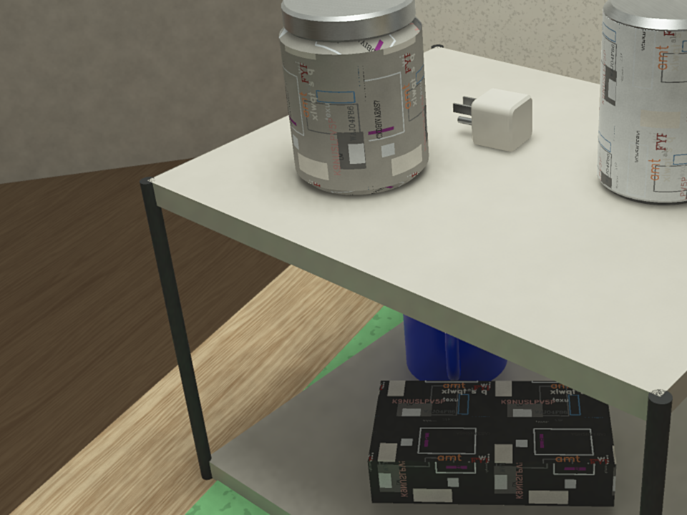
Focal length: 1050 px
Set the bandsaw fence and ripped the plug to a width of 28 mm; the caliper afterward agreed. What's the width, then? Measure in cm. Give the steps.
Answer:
Physical span = 2.8 cm (as stated)
There's nothing to calculate: the width is 2.8 cm.
